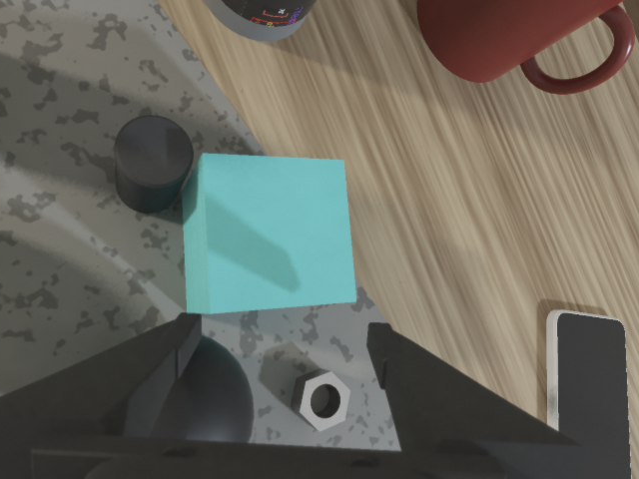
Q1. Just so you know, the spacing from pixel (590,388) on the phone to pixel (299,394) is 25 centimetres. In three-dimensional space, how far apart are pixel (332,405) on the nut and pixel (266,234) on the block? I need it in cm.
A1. About 13 centimetres

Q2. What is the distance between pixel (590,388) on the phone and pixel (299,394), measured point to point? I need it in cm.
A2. 25 centimetres

